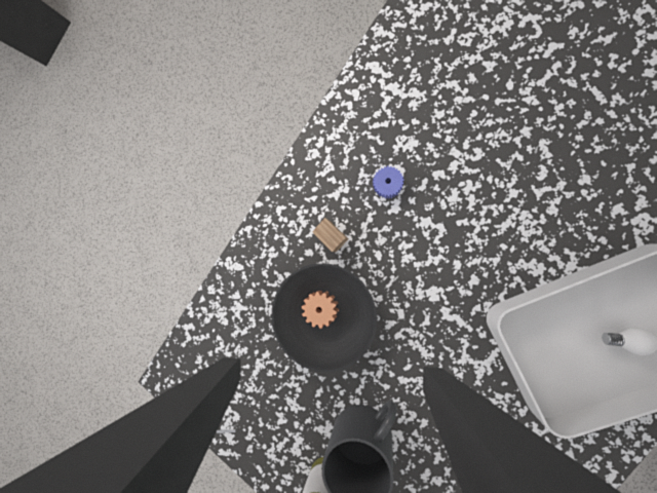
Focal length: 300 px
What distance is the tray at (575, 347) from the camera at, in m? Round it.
~0.36 m
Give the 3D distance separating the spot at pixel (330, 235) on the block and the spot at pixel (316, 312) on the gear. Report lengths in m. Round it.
~0.1 m
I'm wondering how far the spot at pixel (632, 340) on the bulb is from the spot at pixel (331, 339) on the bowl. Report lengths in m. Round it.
~0.34 m
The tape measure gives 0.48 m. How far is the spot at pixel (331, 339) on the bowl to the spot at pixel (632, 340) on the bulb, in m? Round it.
0.48 m
